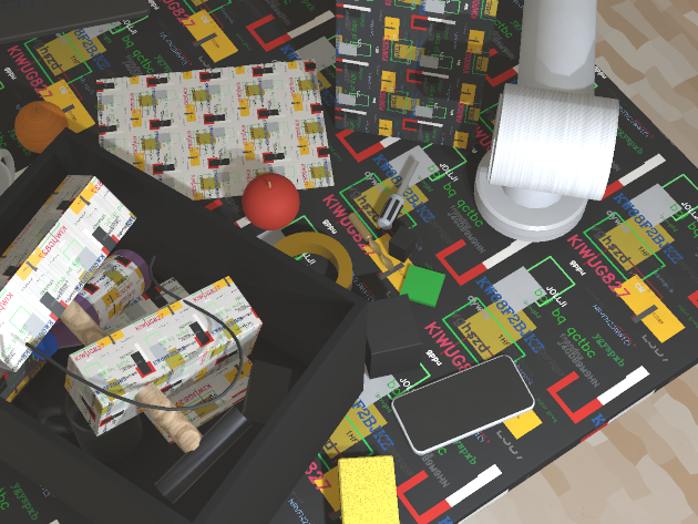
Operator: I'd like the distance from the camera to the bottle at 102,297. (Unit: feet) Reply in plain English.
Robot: Roughly 4.7 feet from the viewpoint.
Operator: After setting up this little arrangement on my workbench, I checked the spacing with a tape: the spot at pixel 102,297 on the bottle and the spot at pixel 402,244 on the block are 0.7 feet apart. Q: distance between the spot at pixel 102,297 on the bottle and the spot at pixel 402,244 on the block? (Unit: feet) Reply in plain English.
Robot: Straight line: 0.7 feet.
